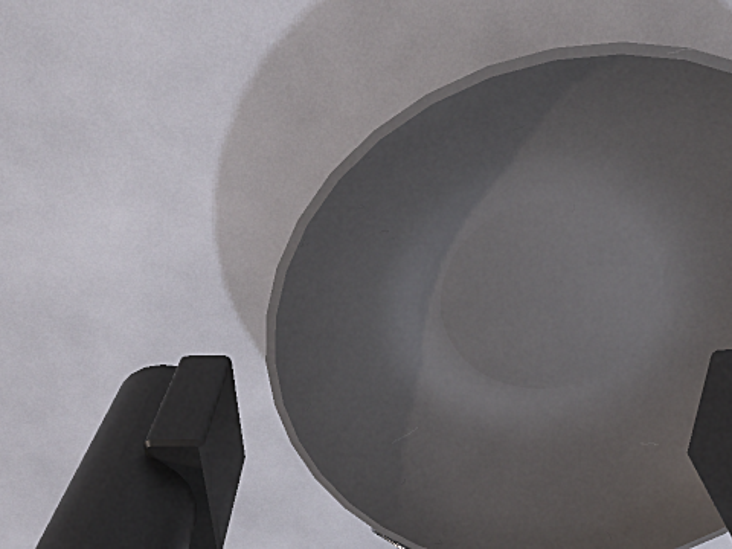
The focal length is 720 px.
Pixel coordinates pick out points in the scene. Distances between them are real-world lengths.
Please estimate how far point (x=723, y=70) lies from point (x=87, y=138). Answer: 7.6 inches
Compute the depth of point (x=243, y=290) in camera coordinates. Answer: 10.5 inches
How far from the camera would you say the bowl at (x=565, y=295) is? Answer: 10.1 inches
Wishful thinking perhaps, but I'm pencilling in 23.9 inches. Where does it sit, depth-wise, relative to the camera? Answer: 10.1 inches
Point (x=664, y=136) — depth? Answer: 8.6 inches
